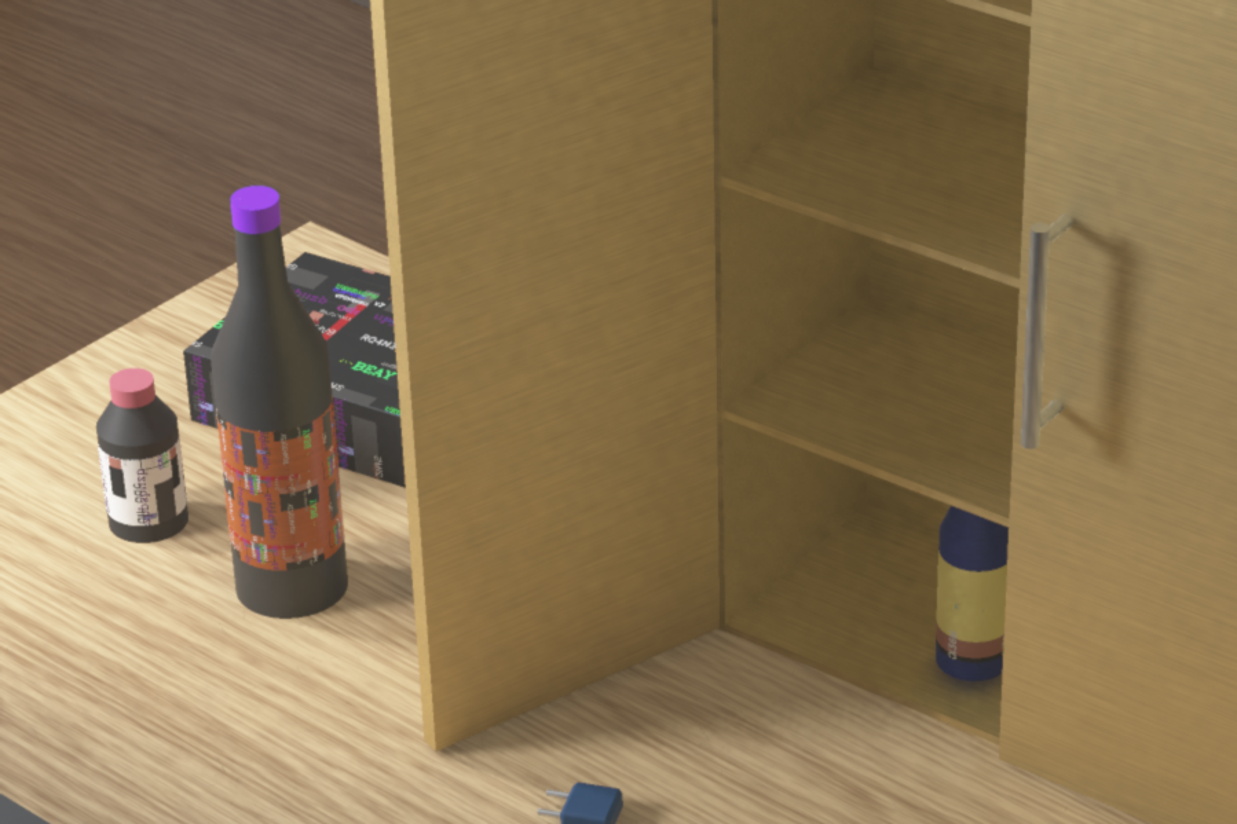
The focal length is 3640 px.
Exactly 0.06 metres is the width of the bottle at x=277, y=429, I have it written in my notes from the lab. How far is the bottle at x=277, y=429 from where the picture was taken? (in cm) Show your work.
Real size ≈ 6.0 cm, as given
Edge pixels: (216, 407), (331, 397)
Size in the image = √((331 − 216)² + (407 − 397)²) = 115 px
Depth = focal length × real size ÷ size in the image = 3640 × 6.0 ÷ 115 = 189.9 cm
